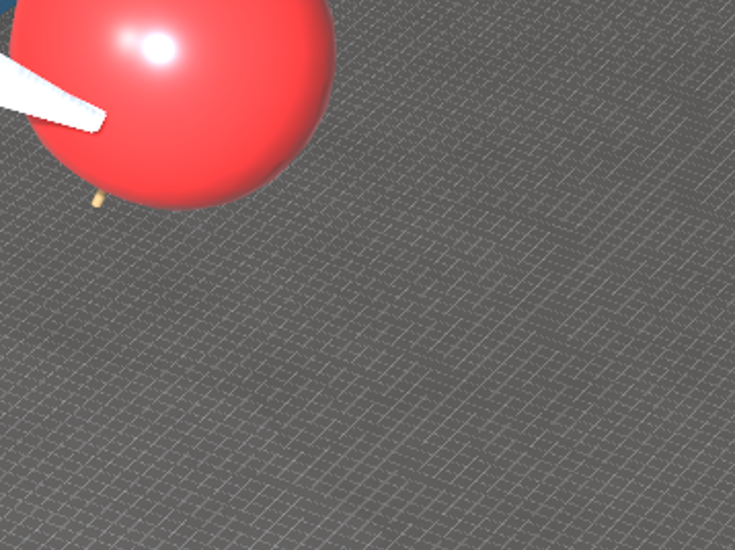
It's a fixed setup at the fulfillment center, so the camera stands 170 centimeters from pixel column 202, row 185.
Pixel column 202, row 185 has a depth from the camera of 170 centimeters.
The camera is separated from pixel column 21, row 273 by 414 centimeters.
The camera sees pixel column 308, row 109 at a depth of 171 centimeters.
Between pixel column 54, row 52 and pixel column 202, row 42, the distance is 5 centimeters.
